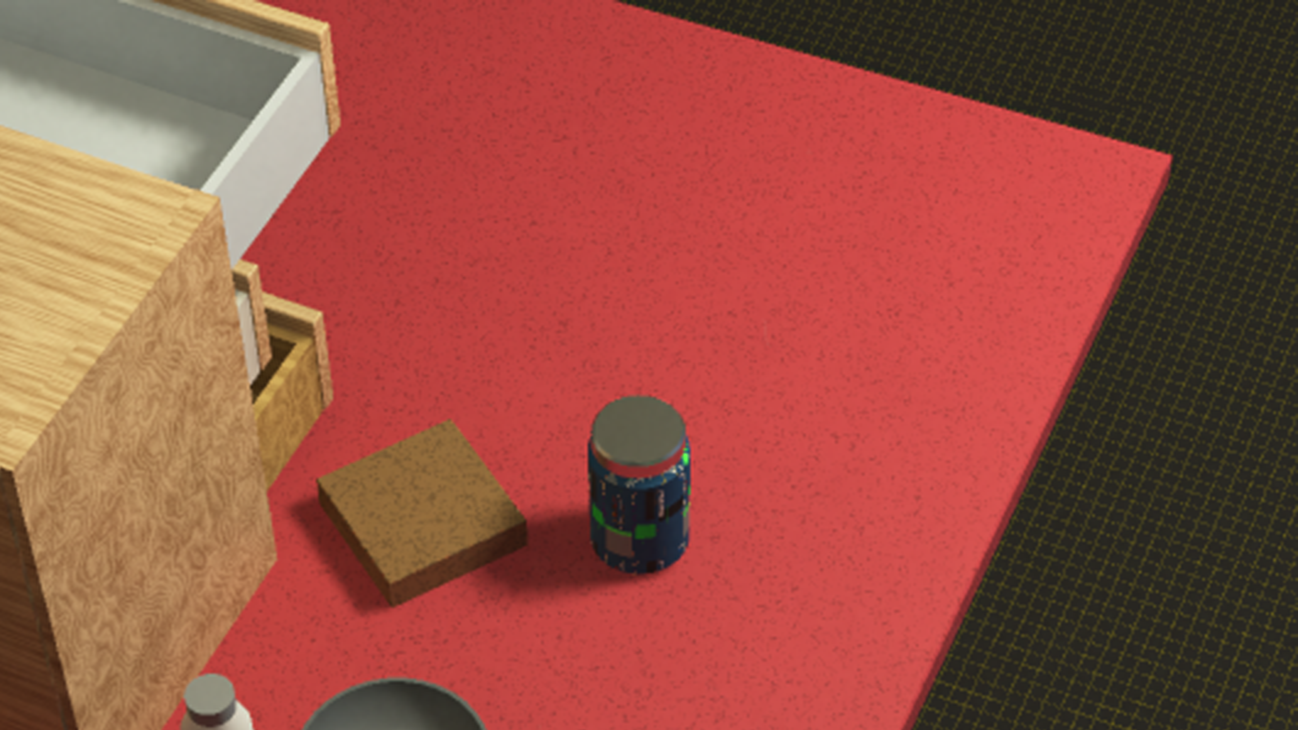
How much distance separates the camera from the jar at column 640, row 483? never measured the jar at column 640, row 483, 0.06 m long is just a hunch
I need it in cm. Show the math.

Physical size ~ 11.9 cm
Opposite edges: (639, 395), (639, 571)
Apparent size = 571 - 395 = 176 px
Focal length ~ 3200 px
Distance from the camera = focal length * physical size / apparent size = 3200 * 11.9 / 176 = 216.4 cm
